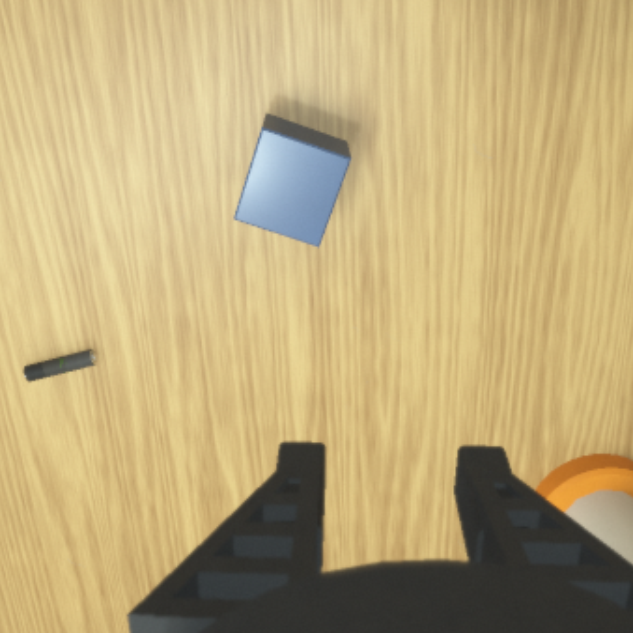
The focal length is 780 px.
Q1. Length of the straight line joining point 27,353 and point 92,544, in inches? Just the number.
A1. 6

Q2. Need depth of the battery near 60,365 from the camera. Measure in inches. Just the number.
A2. 18.9

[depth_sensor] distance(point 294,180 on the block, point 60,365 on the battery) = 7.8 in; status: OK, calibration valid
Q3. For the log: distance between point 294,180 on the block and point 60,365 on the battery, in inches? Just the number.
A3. 7.8

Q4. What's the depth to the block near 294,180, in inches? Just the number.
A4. 16

